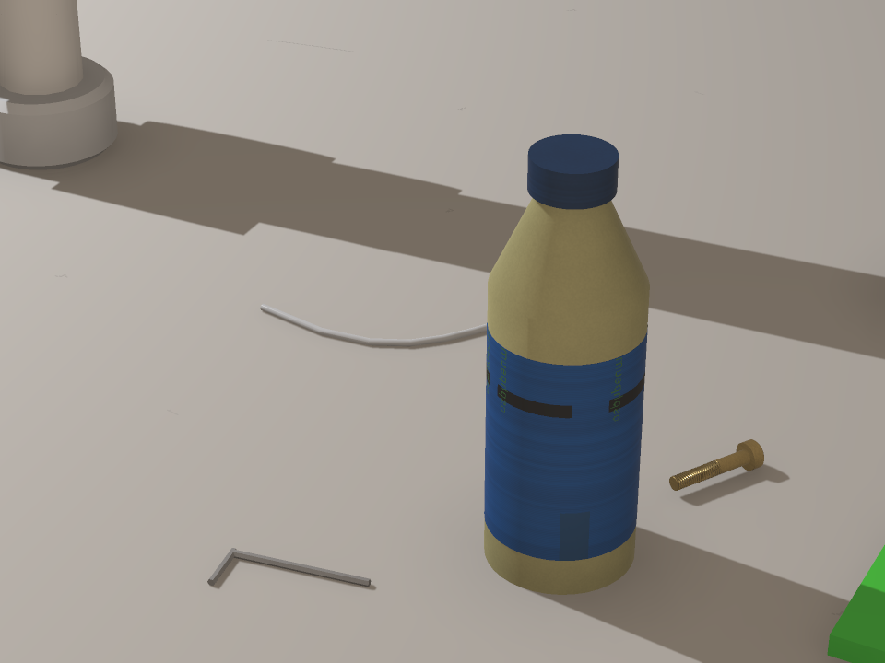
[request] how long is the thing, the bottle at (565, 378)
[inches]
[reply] 6.6 inches.
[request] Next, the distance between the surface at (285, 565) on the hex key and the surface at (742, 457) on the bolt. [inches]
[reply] 7.2 inches.
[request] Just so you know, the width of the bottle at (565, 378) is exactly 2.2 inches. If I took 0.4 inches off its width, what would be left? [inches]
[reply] 1.8 inches.
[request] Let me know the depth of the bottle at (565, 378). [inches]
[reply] 30.5 inches.
